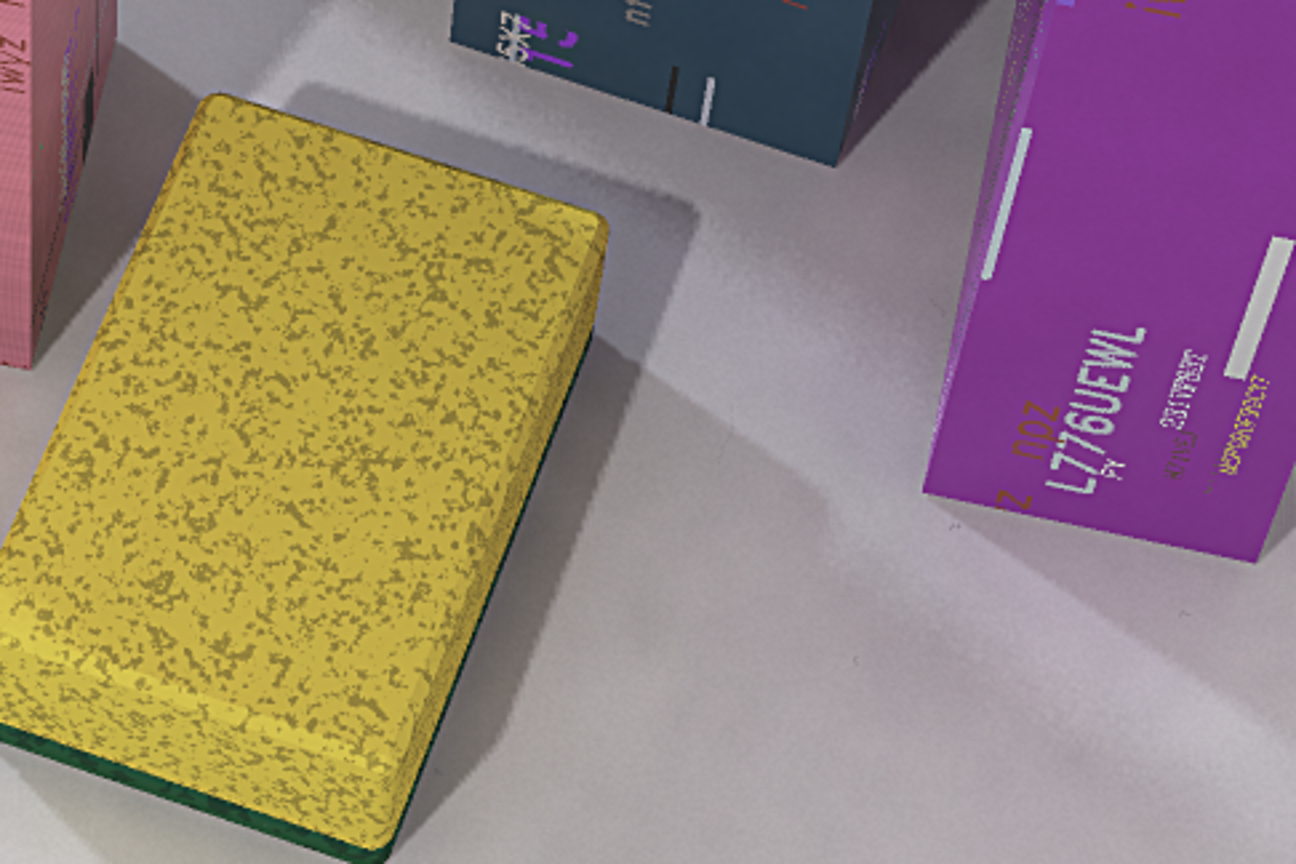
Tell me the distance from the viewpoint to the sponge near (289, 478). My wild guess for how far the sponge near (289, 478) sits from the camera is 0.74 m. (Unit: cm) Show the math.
True size ≈ 11.3 cm
Opposite edges: (157, 795), (409, 152)
Apparent size = √((409 - 157)² + (795 - 152)²) = 691 px
Focal length ≈ 5590 px
Distance from the camera = focal length × true size / apparent size = 5590 × 11.3 / 691 = 91.4 cm
